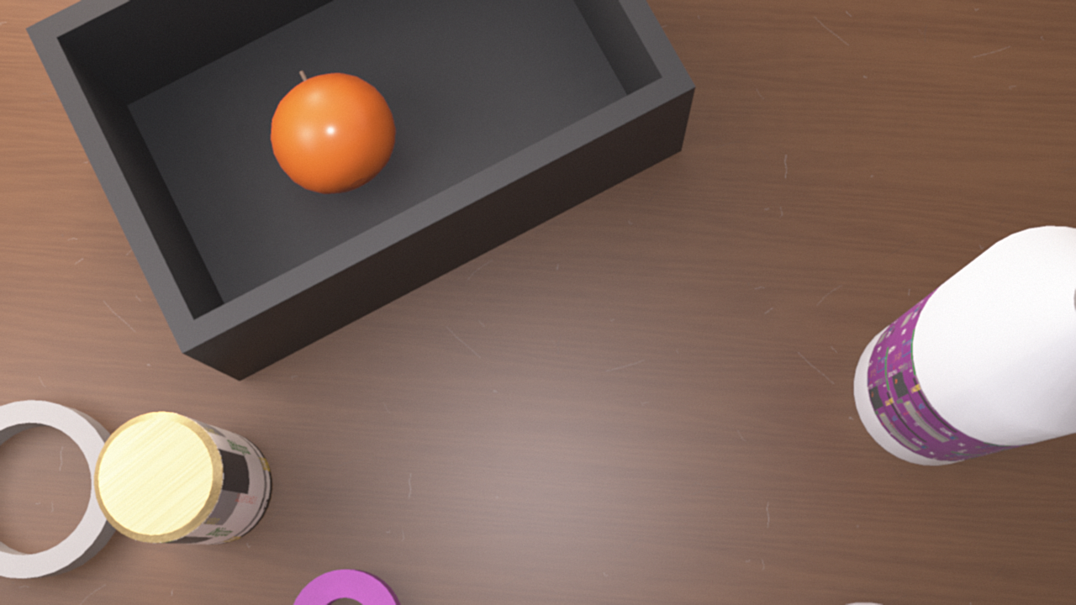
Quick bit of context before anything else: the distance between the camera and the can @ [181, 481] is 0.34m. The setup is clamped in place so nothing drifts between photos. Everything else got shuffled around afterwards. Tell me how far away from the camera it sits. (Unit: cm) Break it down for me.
Depth = 34.0 cm (given)
Answer: 34.0 cm
